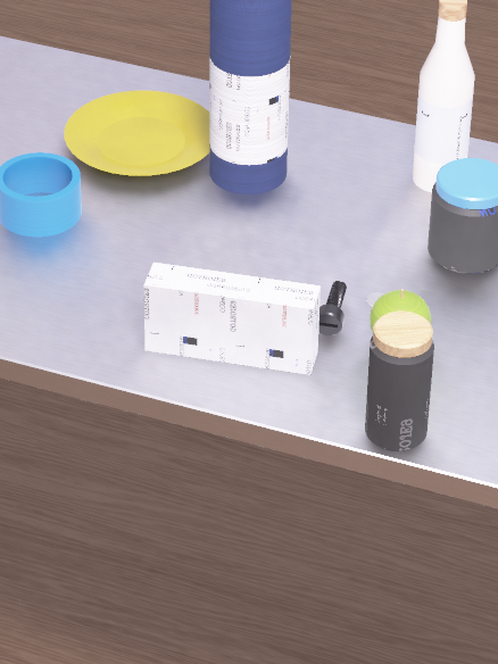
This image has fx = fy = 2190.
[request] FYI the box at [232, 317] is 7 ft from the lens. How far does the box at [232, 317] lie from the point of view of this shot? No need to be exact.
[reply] 7 ft.
